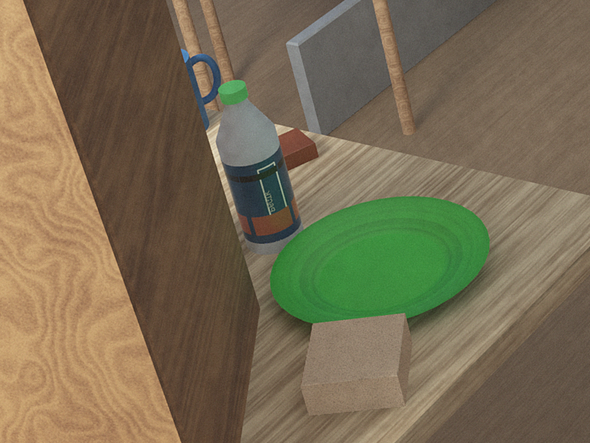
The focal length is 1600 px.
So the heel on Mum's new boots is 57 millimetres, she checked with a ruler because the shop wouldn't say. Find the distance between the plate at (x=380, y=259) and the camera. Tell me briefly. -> The z-distance from the camera to the plate at (x=380, y=259) is 1706 millimetres.
